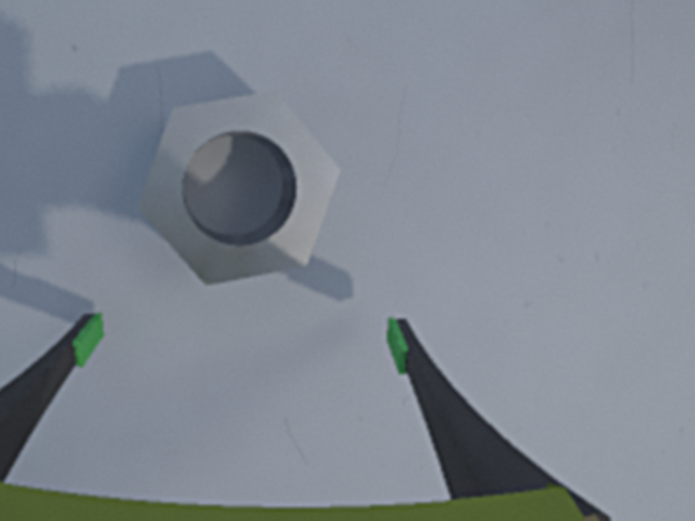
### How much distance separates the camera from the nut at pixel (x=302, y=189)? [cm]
Approx. 12.8 cm

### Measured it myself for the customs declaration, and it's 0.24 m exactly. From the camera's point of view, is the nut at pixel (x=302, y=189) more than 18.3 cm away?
Yes

